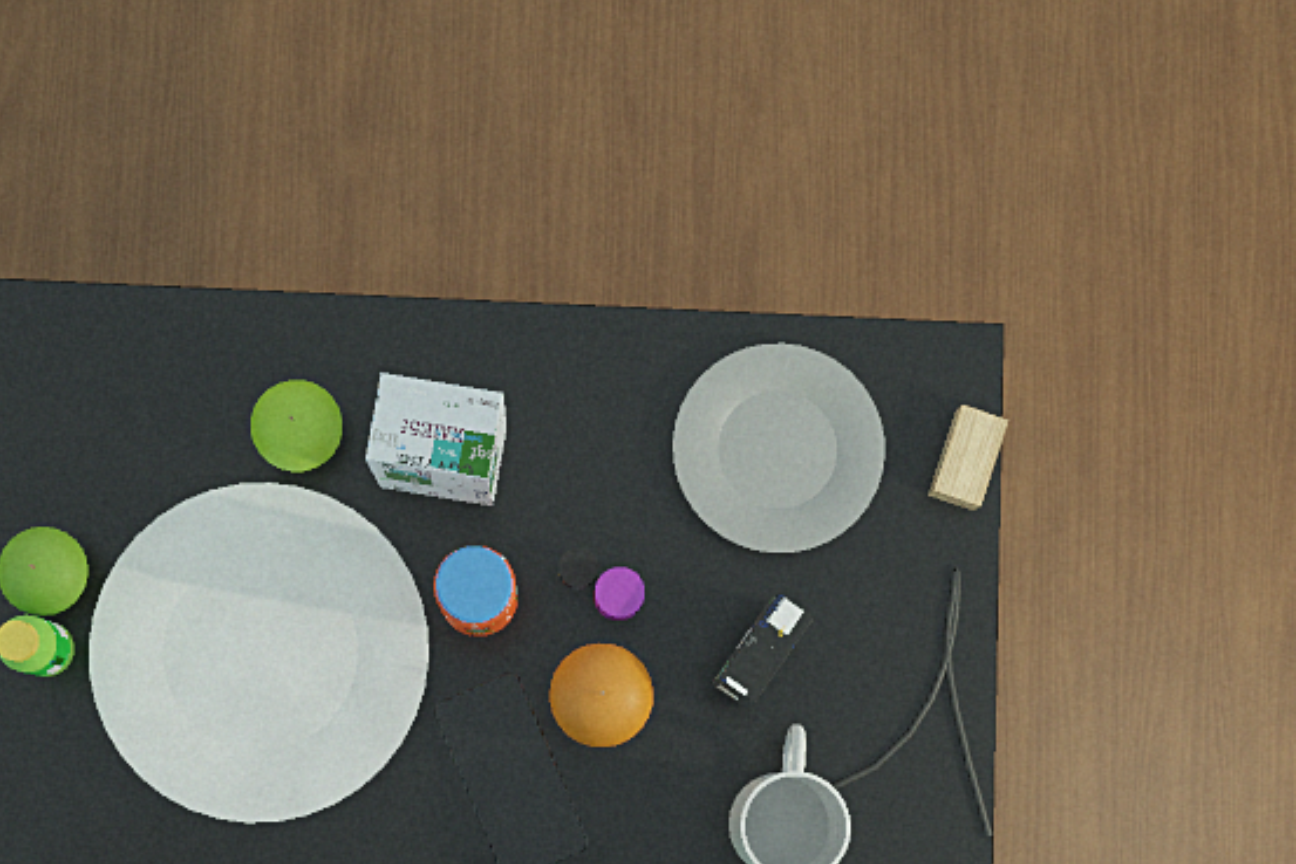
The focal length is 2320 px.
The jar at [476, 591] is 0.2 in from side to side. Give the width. About 0.2ft, going by the photo. Is 0.2 in a typo?
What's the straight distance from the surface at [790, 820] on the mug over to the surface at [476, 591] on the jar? My estimate is 1.1ft.
